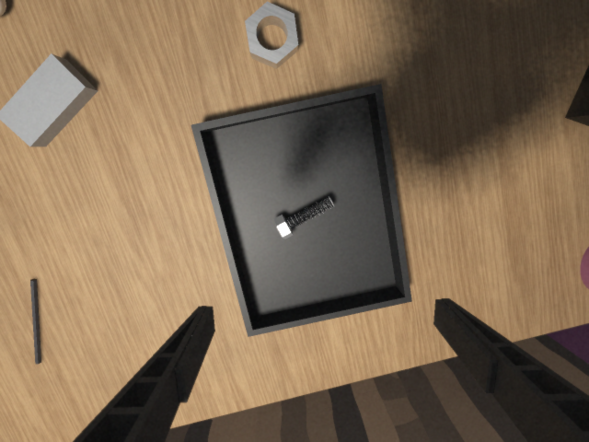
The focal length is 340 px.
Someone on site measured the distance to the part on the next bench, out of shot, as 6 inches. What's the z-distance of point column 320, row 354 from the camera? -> The camera is 11 inches from point column 320, row 354.
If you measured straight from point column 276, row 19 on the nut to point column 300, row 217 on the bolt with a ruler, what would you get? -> About 5 inches, straight-line.
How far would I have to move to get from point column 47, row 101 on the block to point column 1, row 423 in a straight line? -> About 11 inches, straight-line.
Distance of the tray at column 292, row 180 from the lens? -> Somewhere near 10 inches.
